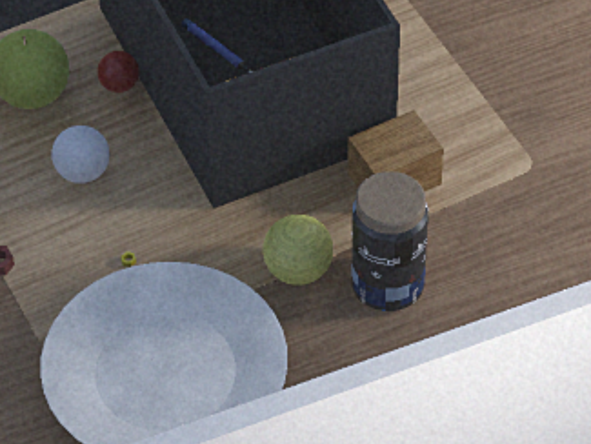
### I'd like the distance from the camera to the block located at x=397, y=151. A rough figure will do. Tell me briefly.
About 7 ft from the camera.

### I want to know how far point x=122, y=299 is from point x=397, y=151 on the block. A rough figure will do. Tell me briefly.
Roughly 1 ft in a straight line.

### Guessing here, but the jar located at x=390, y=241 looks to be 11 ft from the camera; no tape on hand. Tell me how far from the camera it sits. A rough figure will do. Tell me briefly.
7 ft or so.

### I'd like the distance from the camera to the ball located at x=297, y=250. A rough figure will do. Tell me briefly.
About 7 ft.

